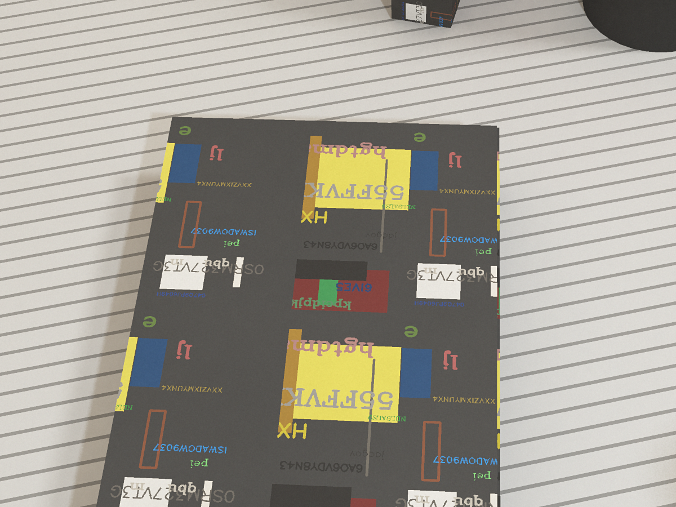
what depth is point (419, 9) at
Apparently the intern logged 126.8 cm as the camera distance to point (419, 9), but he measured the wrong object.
58.7 cm
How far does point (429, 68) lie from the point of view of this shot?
57.7 cm
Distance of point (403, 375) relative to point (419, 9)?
19.8 cm
